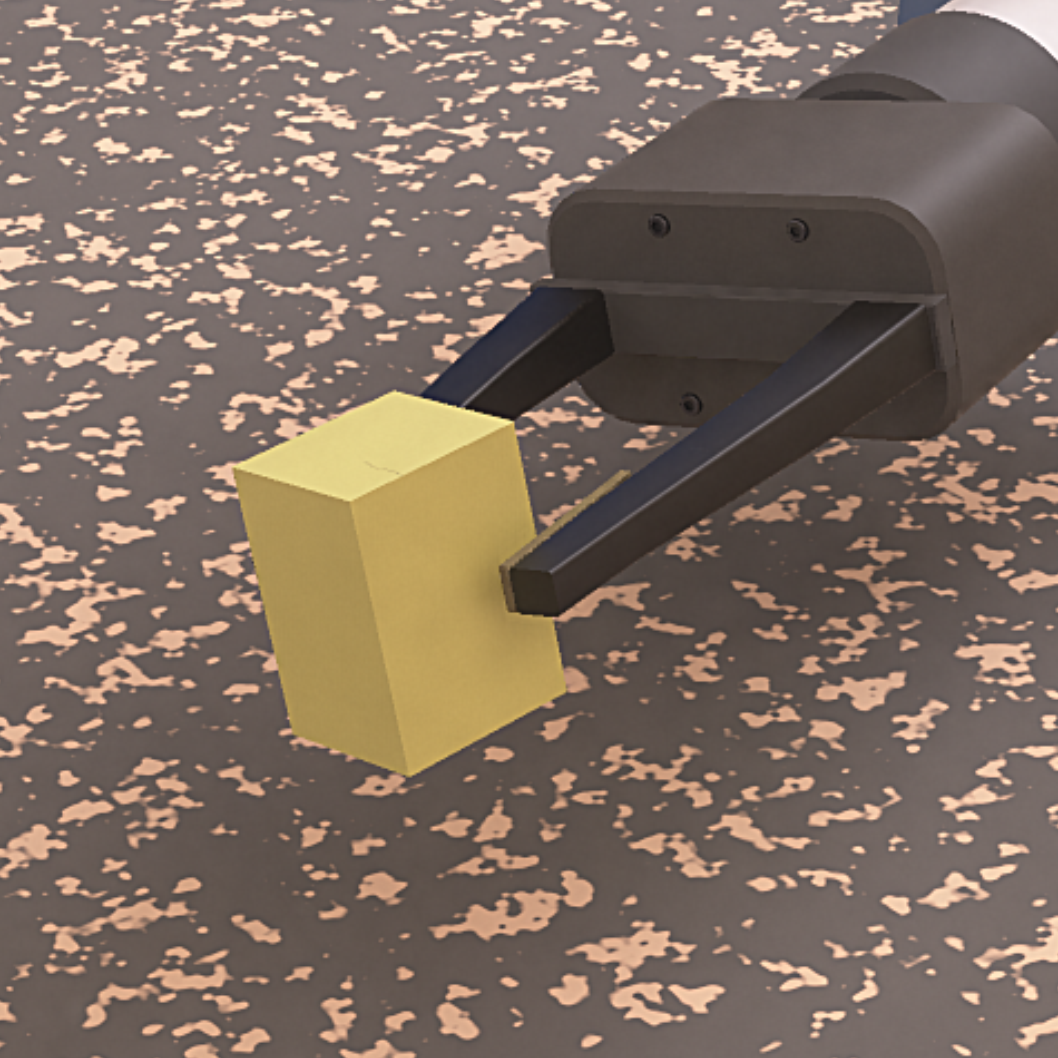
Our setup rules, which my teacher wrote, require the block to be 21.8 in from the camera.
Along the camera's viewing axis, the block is 29.2 in out.
